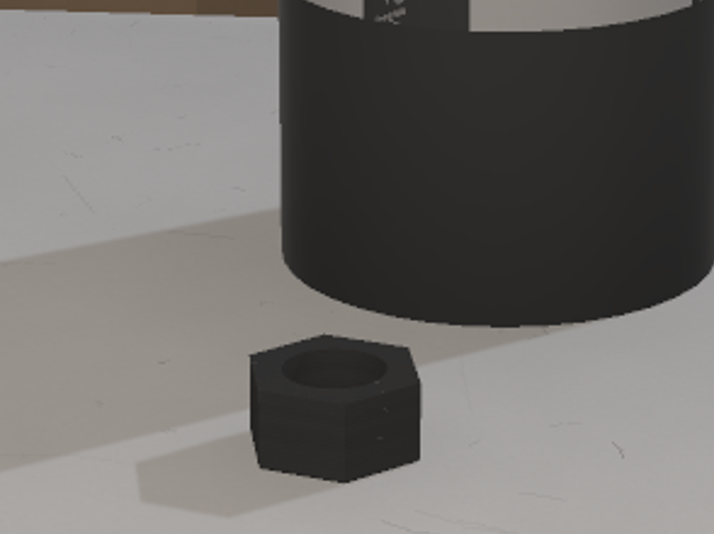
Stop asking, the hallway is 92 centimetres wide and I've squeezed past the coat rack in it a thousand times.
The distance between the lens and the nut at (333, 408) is 39 centimetres.
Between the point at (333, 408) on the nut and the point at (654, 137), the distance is 7 centimetres.
